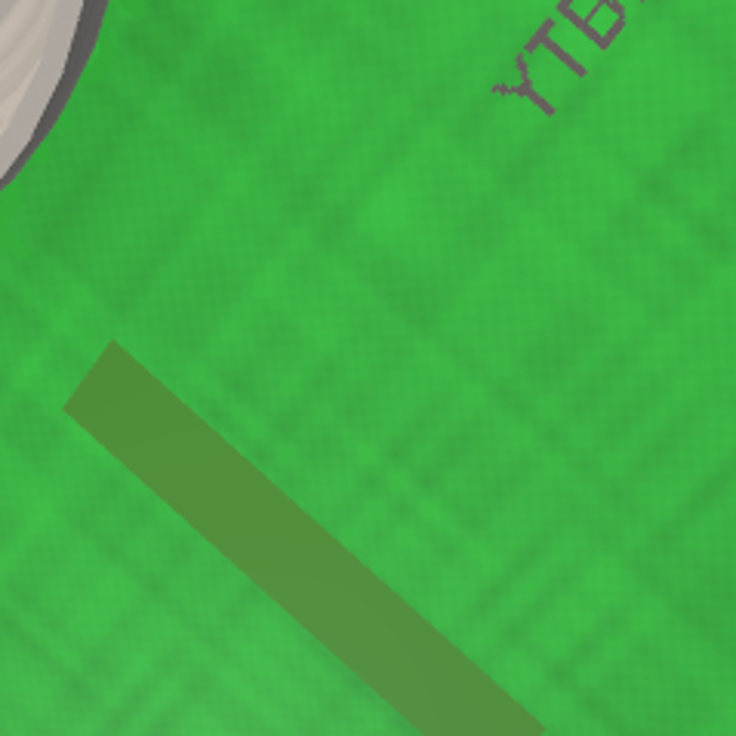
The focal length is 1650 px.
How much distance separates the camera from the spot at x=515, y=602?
22.9cm
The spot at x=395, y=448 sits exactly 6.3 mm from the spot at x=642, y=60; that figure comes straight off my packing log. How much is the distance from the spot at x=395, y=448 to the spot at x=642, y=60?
I think there's been a mix-up: it looks like 6.3cm, not 6.3 mm.
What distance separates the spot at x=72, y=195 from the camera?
23.7cm
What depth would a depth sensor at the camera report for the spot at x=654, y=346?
21.3cm
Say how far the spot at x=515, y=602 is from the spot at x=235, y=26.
8.7cm
